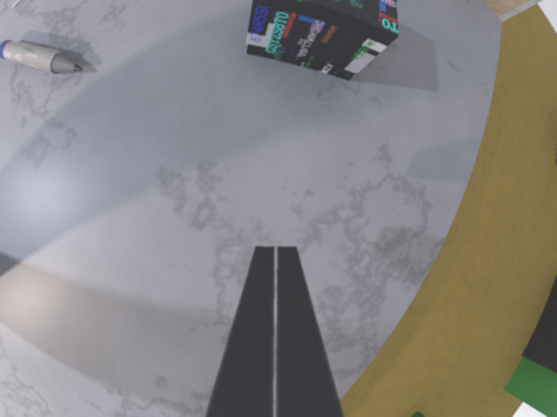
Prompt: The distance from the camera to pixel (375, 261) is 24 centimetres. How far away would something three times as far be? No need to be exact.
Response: 72 centimetres.

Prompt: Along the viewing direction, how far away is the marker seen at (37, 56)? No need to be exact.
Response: Approx. 15 centimetres.

